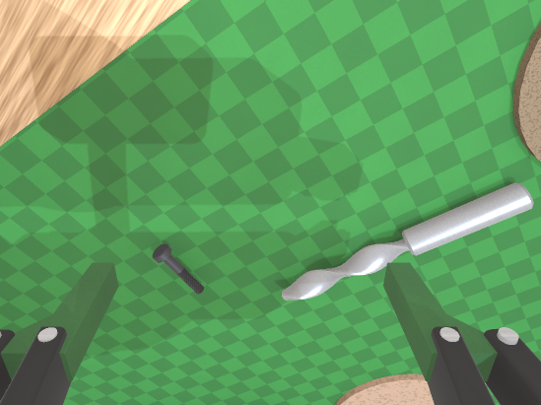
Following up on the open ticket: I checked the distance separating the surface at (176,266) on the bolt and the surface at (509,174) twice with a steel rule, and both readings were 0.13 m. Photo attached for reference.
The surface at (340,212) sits 0.151 m from the camera.
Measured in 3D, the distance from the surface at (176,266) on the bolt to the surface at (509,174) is 0.13 m.
